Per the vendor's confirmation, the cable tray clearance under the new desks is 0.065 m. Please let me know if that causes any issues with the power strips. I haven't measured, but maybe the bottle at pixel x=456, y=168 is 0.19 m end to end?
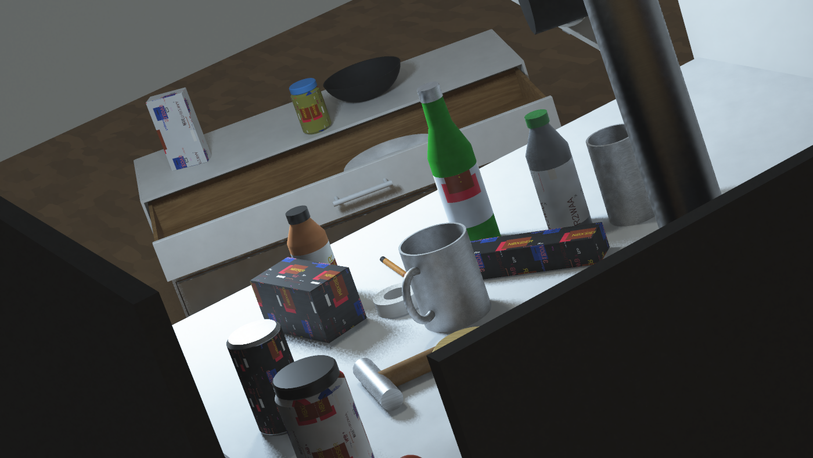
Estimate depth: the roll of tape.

~2.45 m.

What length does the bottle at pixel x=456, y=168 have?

~0.22 m.

